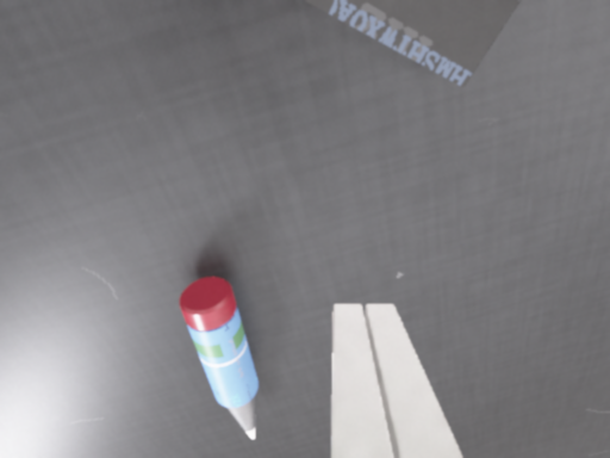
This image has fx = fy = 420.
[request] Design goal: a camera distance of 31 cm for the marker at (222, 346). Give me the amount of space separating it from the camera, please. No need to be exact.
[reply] 15 cm
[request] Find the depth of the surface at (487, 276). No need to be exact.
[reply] 18 cm
